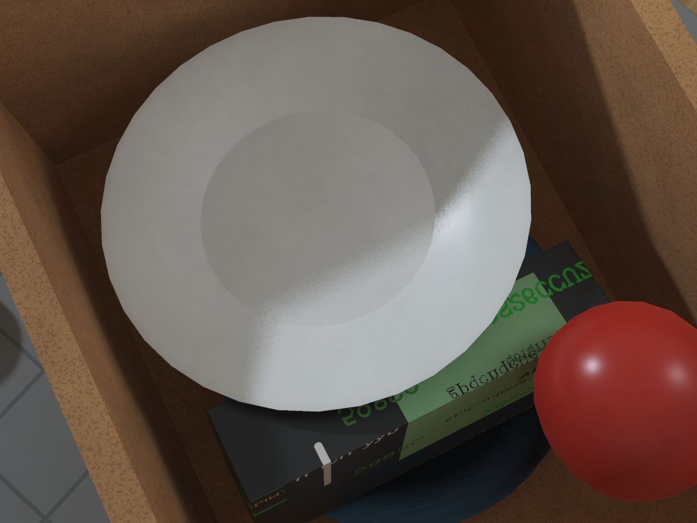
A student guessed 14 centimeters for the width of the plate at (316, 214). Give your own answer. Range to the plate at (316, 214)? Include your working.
Physical span ≈ 17.7 cm
Edges: (101, 214), (530, 214)
Apparent span = 530 − 101 = 429 px
Focal length ≈ 970 px
Depth = focal length × physical span / apparent span = 970 × 17.7 / 429 = 40.0 cm
